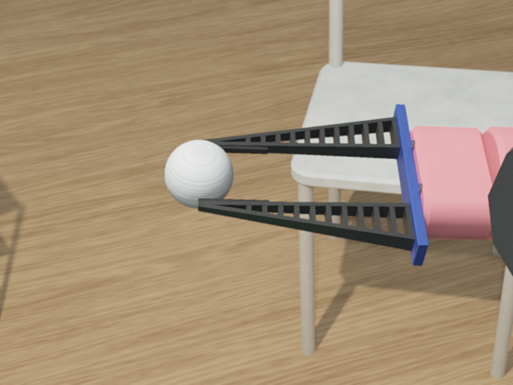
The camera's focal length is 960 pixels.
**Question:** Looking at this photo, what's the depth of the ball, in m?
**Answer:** 0.535 m, roughly.

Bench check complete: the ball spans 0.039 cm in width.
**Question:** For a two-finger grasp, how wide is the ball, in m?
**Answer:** It looks closer to 0.039 m, so I'd double-check that 0.039 cm.

